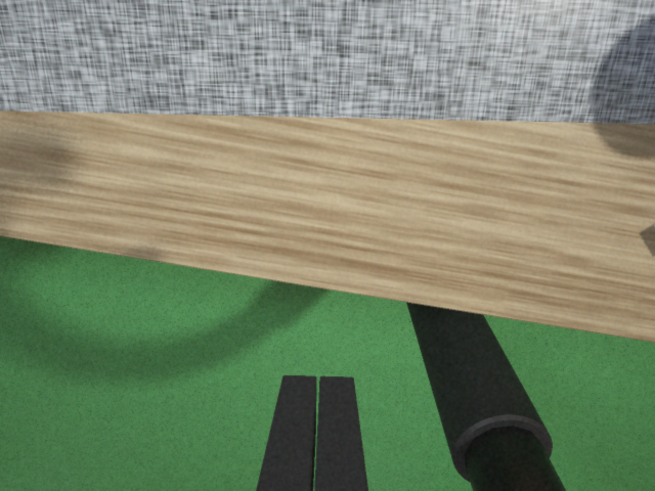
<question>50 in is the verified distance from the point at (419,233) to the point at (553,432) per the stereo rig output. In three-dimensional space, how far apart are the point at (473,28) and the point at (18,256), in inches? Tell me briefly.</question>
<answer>46.7 in</answer>
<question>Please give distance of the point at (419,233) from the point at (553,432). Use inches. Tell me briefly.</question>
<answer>You said it's 50 in.</answer>
